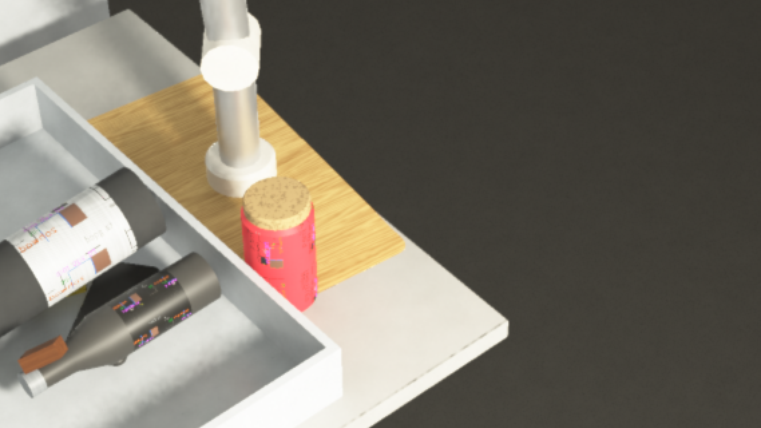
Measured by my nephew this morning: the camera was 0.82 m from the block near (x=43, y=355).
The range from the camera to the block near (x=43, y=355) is 0.82 m.
